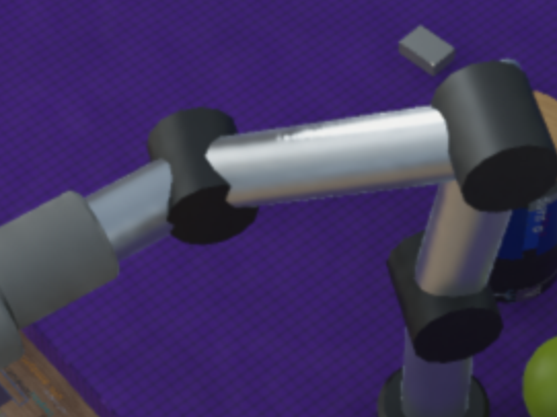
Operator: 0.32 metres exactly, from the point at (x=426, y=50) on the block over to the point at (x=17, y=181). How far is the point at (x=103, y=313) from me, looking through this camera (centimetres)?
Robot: 135.3 cm
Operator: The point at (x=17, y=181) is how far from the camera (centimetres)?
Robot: 142.4 cm
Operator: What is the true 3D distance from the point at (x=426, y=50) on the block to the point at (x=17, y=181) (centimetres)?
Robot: 32 cm
